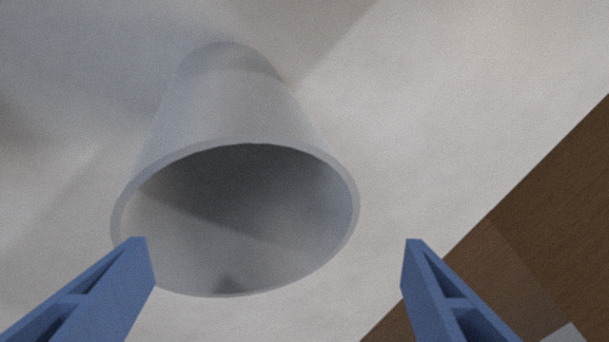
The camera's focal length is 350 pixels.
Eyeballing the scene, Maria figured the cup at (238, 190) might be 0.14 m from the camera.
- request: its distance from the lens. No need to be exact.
Roughly 0.19 m.
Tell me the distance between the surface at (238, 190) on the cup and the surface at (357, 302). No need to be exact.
Roughly 0.29 m.
